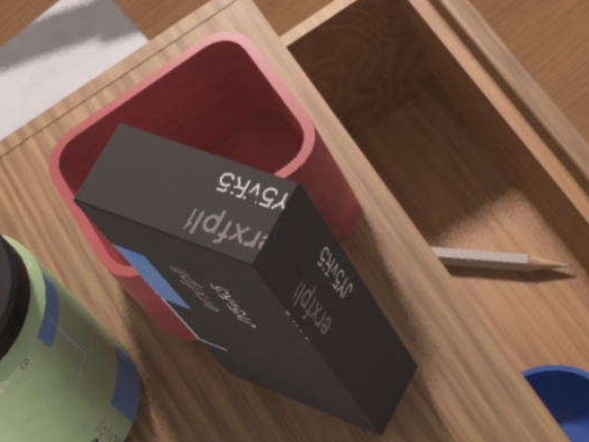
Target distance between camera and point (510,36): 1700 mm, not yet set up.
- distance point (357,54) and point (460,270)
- 134 mm
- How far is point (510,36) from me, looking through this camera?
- 2297 mm
